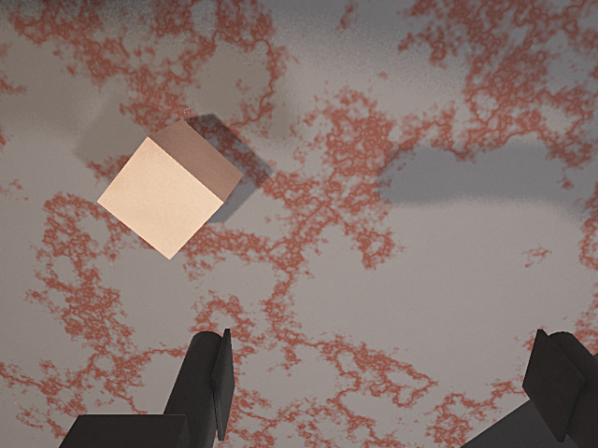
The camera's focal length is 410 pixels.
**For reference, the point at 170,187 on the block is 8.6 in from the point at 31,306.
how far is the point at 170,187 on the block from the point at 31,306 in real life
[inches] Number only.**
8.6

